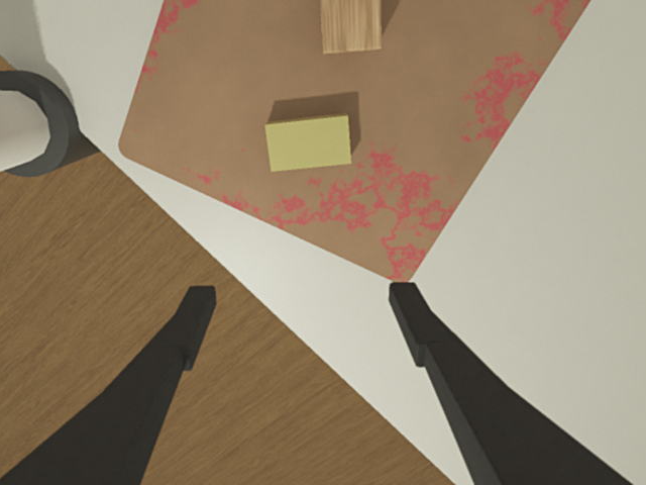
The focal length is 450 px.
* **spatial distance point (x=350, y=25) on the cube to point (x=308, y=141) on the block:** 0.09 m
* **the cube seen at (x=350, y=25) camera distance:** 0.33 m
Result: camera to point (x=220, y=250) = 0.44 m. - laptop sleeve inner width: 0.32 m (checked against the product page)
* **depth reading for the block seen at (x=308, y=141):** 0.38 m
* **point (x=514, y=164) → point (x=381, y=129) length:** 0.12 m
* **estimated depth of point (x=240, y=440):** 1.33 m
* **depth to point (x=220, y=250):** 0.44 m
